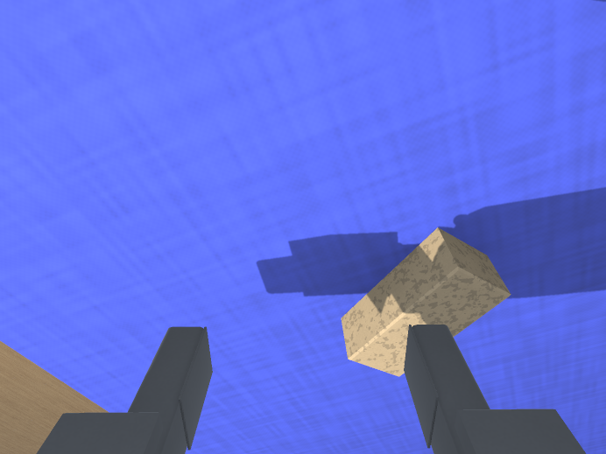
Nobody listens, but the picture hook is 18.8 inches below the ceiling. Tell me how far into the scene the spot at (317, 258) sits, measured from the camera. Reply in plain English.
Around 6.3 inches.
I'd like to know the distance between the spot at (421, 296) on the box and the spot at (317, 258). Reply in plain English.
Looks like 1.6 inches.
